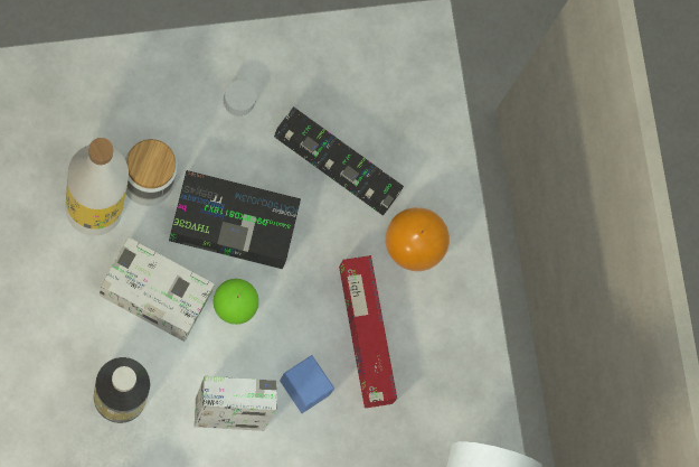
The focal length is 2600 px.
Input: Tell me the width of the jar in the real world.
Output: 0.06 m.
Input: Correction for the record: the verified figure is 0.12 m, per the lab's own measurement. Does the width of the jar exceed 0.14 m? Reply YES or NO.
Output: NO.
